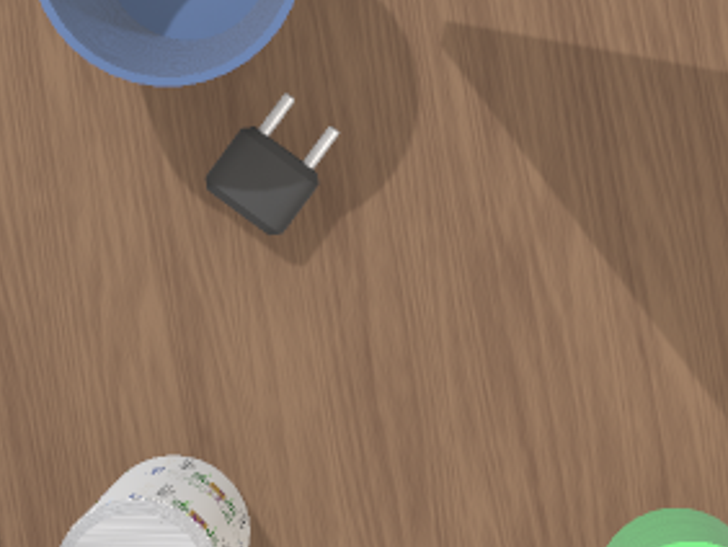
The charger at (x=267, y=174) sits 113 cm from the camera.
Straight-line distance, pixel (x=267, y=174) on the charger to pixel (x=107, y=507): 15 cm.
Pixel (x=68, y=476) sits 117 cm from the camera.
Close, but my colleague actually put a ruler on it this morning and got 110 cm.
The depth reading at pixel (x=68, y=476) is 110 cm.
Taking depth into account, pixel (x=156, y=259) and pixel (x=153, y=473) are 9 cm apart.
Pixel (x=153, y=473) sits 104 cm from the camera.
